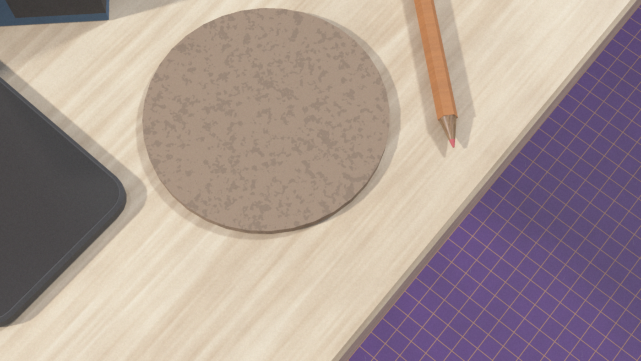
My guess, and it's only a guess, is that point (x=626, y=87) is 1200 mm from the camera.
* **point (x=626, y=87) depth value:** 1348 mm
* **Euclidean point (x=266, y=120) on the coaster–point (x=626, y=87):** 1080 mm
